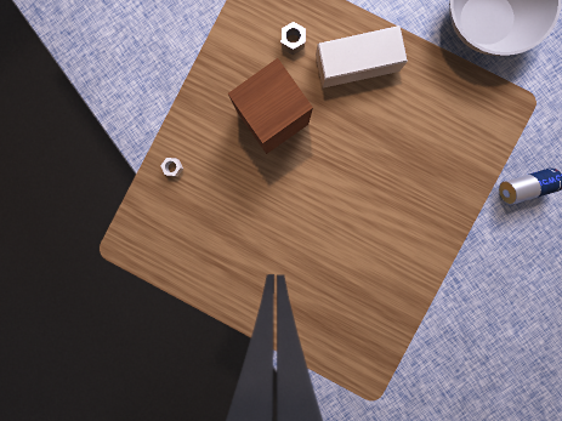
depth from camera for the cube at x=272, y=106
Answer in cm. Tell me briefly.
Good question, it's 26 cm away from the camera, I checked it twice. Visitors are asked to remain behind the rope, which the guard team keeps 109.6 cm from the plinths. Based on your figure, 26 cm.
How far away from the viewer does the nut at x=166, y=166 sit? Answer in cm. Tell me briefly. That's 30.8 cm.
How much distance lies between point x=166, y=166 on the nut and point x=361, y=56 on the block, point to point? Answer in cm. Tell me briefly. It comes to 20.9 cm.
